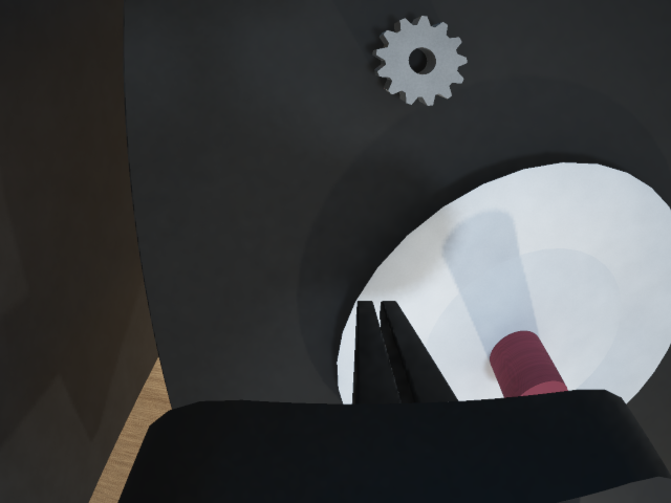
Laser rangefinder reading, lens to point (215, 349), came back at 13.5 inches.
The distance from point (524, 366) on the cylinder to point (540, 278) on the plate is 2.8 inches.
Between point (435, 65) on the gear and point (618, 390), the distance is 15.1 inches.
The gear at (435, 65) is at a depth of 8.5 inches.
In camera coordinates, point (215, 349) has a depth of 13.5 inches.
